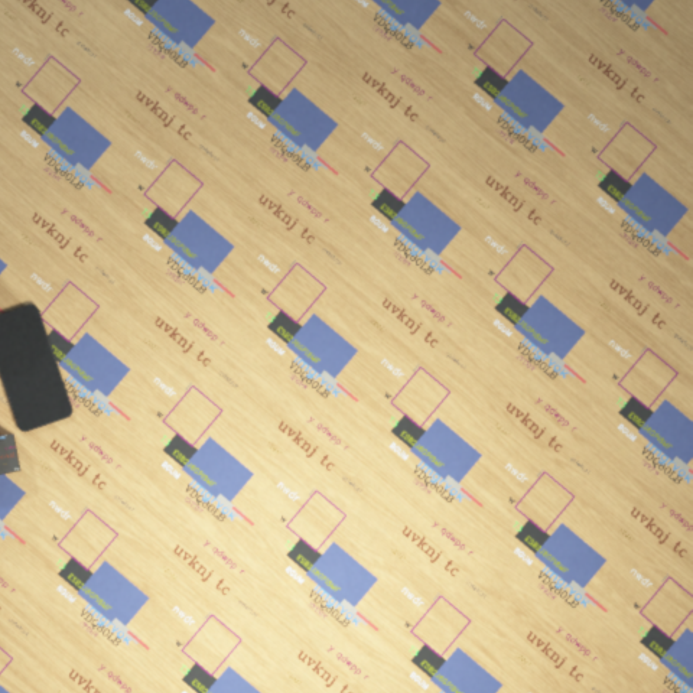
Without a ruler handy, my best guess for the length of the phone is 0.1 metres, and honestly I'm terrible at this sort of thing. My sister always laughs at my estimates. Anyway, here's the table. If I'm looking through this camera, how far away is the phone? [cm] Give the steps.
Real size ≈ 15.5 cm
Opposite edges: (8, 311), (47, 424)
Apparent size = √((47 - 8)² + (424 - 311)²) = 120 px
Focal length ≈ 3110 px
Depth = focal length × real size / apparent size = 3110 × 15.5 / 120 = 401.7 cm
